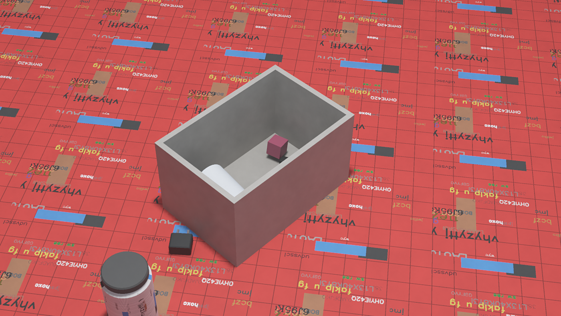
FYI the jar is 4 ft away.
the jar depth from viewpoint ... 4 ft
